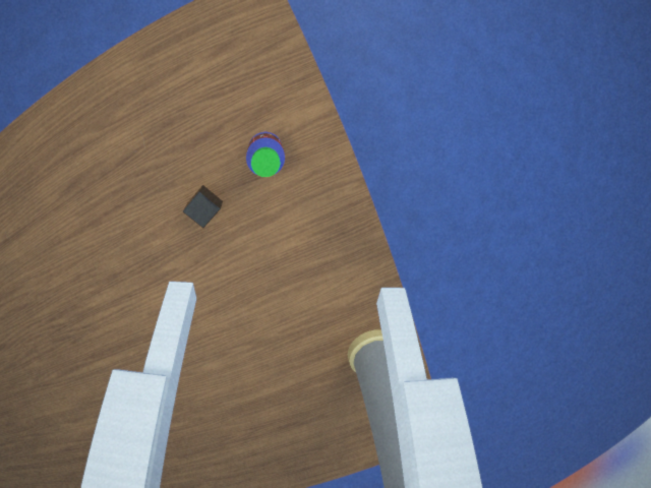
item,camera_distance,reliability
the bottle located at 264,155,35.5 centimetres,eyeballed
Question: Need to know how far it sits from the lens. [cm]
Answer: Estimated at 37.7 centimetres.

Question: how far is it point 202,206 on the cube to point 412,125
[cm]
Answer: About 103.8 centimetres, straight-line.

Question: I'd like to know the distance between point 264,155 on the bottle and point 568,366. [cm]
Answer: Somewhere around 258 centimetres.

